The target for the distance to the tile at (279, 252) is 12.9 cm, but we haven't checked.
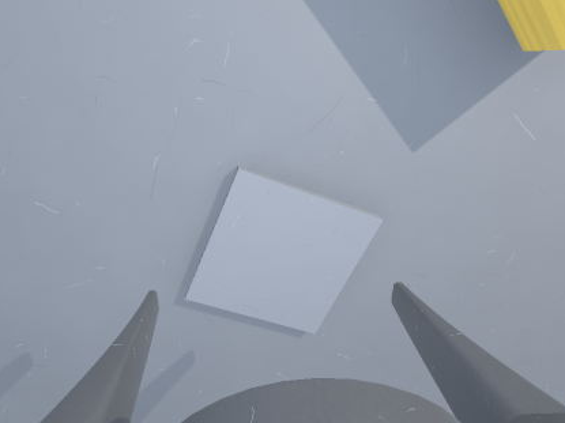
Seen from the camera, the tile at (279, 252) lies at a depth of 16.7 cm.
